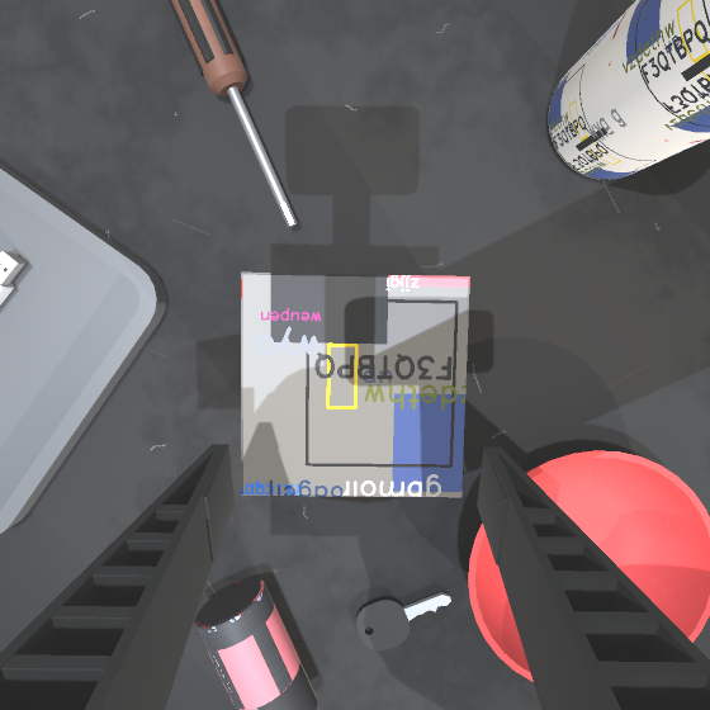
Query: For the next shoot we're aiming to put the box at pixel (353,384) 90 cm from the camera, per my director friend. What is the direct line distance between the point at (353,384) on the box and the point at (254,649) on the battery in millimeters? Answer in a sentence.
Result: I get 132mm.
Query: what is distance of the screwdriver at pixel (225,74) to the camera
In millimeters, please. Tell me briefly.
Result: Looks like 209mm.
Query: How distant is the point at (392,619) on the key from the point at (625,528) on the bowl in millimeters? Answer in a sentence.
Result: They're about 119mm apart.
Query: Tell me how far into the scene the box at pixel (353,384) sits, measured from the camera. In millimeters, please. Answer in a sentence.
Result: I'd say 166mm.
